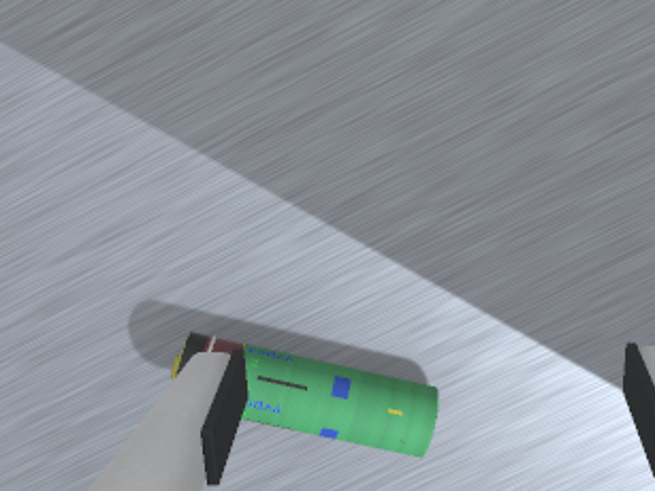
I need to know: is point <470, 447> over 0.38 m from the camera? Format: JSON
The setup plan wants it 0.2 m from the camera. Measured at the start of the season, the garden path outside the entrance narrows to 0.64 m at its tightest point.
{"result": false}
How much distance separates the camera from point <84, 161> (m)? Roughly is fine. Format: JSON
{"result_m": 0.22}
